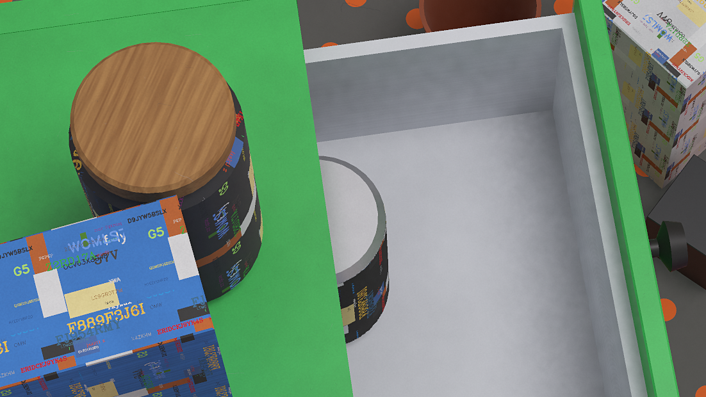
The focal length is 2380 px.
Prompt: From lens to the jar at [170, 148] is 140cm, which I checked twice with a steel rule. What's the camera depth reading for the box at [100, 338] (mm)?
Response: Around 1343 millimeters

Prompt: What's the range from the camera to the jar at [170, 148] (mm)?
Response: 1400 millimeters

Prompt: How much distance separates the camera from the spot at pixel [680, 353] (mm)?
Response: Around 2022 millimeters

